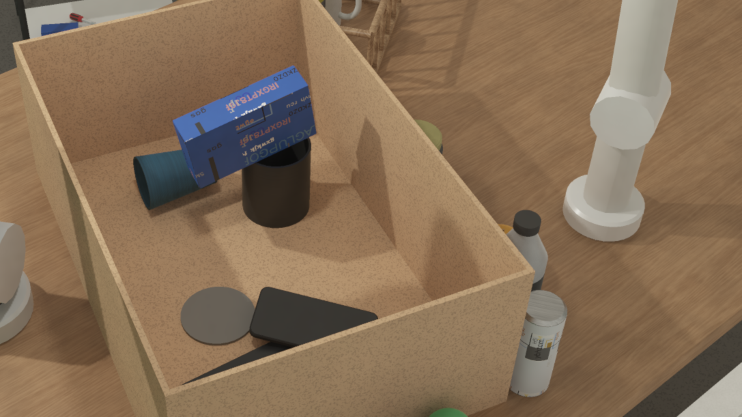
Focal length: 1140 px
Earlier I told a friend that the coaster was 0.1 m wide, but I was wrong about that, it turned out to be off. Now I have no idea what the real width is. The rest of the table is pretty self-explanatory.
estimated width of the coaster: 0.09 m.
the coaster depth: 1.4 m.
